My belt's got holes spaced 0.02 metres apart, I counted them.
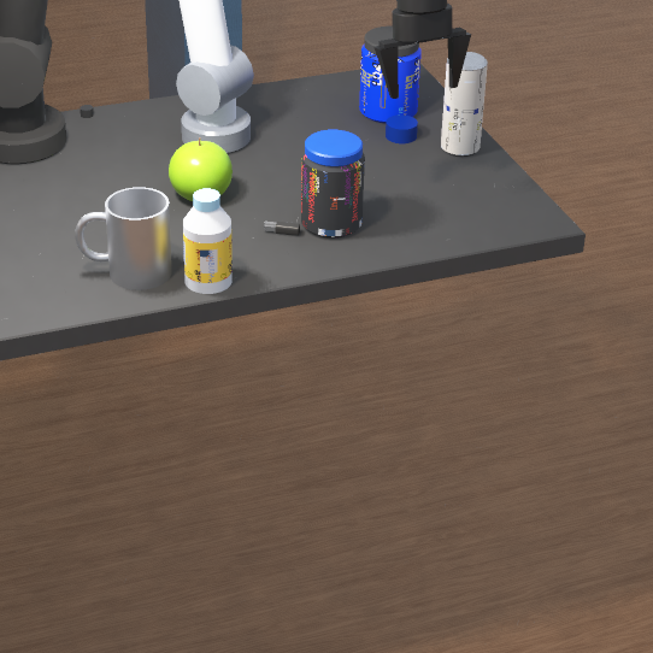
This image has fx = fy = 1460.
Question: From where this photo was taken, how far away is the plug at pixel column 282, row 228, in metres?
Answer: 1.78 metres.

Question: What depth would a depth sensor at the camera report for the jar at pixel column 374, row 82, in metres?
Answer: 1.99 metres.

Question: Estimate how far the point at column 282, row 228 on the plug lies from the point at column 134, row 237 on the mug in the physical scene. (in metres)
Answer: 0.22 metres.

